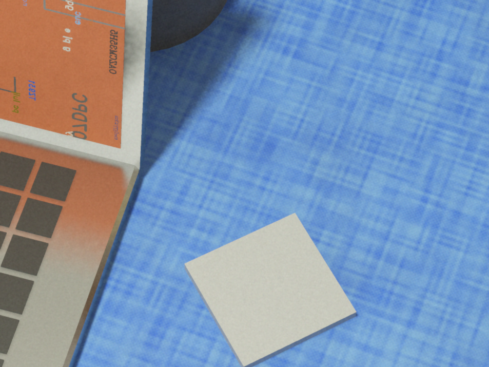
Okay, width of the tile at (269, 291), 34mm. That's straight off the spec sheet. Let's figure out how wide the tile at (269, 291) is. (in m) 0.034 m
